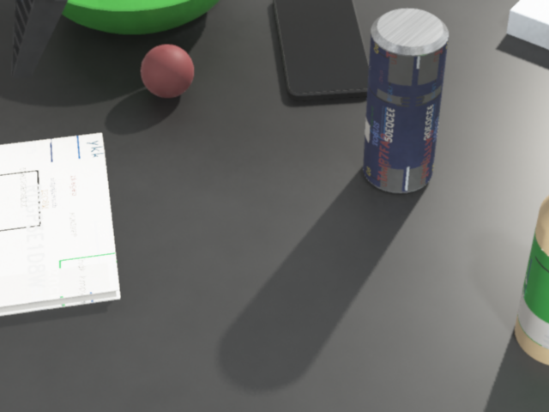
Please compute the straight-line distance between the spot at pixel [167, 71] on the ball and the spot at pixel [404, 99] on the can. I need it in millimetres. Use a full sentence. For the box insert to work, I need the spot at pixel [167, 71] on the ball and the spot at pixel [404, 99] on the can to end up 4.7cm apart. Going straight from the spot at pixel [167, 71] on the ball to the spot at pixel [404, 99] on the can covers 215 millimeters.
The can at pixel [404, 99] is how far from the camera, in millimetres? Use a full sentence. The depth of the can at pixel [404, 99] is 782 millimeters.
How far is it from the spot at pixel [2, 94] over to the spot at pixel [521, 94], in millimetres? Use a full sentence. The 3D distance between the spot at pixel [2, 94] and the spot at pixel [521, 94] comes to 427 millimeters.
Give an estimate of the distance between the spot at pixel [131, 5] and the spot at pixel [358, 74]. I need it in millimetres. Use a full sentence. Taking depth into account, the spot at pixel [131, 5] and the spot at pixel [358, 74] are 226 millimeters apart.
